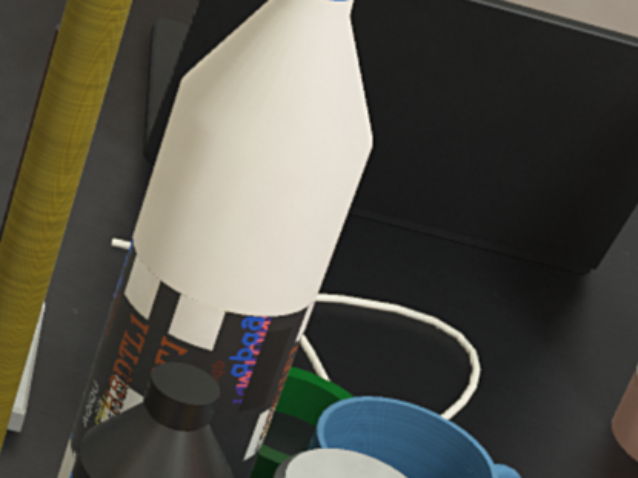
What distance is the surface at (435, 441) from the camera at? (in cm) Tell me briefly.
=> I'd estimate 105.1cm.
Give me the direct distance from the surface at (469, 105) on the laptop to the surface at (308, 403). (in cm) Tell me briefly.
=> approx 25.2cm
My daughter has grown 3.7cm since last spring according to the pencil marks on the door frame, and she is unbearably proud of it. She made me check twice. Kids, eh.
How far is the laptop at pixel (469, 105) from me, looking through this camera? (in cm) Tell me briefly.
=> Estimated at 132.2cm.
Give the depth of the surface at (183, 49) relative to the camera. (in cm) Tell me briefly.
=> Looks like 130.2cm.
